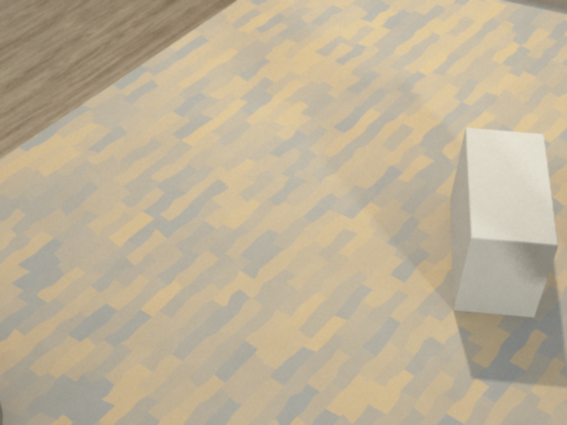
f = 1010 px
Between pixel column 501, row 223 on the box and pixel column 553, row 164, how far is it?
19.8 cm.
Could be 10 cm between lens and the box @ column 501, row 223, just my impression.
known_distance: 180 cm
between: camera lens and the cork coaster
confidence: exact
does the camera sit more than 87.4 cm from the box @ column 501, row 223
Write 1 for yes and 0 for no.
0
